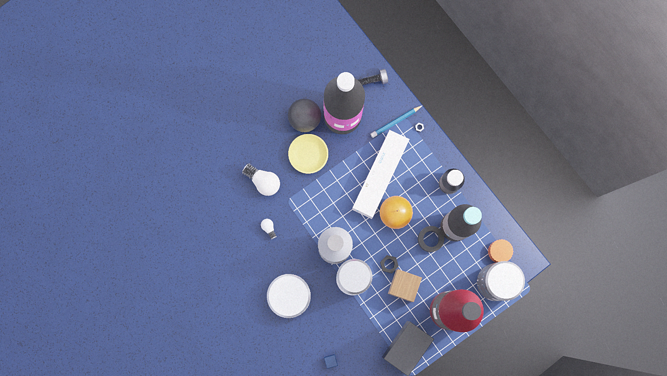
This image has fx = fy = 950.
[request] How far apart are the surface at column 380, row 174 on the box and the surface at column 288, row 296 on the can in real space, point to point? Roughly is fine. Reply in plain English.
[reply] Going straight from the surface at column 380, row 174 on the box to the surface at column 288, row 296 on the can covers 0.3 meters.
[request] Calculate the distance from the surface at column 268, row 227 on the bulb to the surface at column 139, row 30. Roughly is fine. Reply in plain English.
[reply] The 3D distance between the surface at column 268, row 227 on the bulb and the surface at column 139, row 30 comes to 0.5 meters.
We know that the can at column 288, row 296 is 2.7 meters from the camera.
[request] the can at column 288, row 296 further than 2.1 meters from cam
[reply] yes
